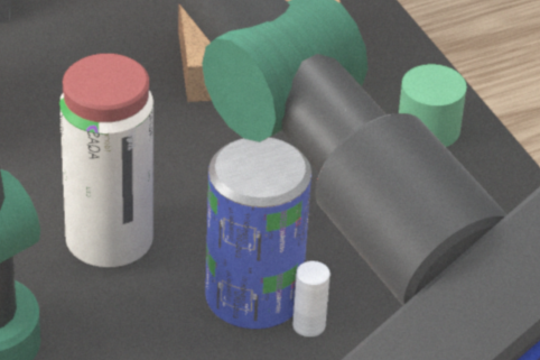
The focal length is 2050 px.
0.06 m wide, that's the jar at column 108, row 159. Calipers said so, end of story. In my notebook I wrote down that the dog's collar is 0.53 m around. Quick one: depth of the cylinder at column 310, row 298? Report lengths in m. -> Depth: 1.35 m.
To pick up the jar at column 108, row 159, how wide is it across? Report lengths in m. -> 0.06 m
